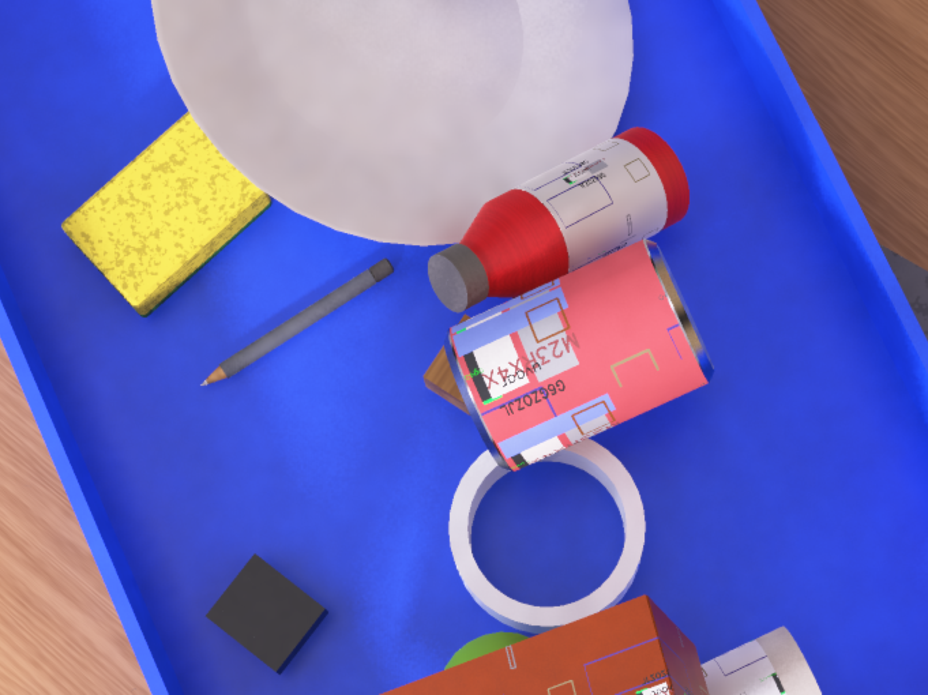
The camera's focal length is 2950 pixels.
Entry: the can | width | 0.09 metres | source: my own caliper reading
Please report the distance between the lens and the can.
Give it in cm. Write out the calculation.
Actual size ≈ 9.0 cm (your figure)
Endpoints: (544, 285), (609, 427)
Apparent size = √((609 − 544)² + (427 − 285)²) = 156 px
Distance = focal length × actual size / apparent size = 2950 × 9.0 / 156 = 170.2 cm
